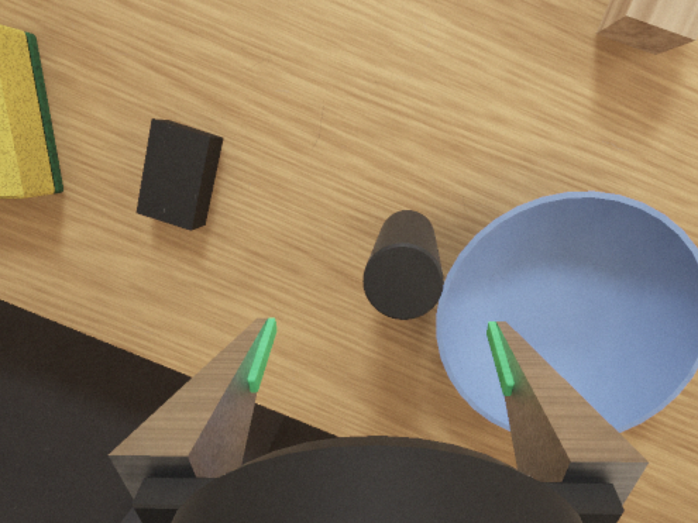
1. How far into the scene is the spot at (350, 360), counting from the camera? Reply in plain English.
Measured from the camera, the spot at (350, 360) is 28 centimeters away.
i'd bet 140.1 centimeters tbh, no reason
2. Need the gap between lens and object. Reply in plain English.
The spot at (350, 360) sits 28 centimeters from the camera.
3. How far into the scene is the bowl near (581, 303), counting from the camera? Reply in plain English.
The range from the camera to the bowl near (581, 303) is 24.2 centimeters.
